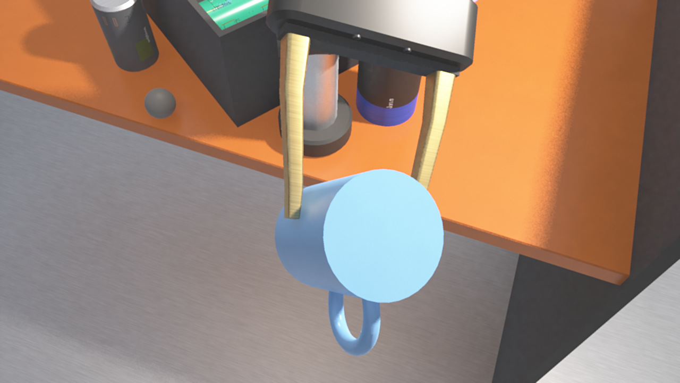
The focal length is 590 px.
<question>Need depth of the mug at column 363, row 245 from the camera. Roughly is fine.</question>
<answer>The camera sees the mug at column 363, row 245 at a depth of 31 centimeters.</answer>
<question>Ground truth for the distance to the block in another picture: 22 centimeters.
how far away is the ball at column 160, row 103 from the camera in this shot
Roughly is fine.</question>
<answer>The ball at column 160, row 103 sits 81 centimeters from the camera.</answer>
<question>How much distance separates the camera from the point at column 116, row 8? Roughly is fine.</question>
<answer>The camera depth at the point at column 116, row 8 is 79 centimeters.</answer>
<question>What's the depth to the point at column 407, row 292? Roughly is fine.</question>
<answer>The camera is separated from the point at column 407, row 292 by 32 centimeters.</answer>
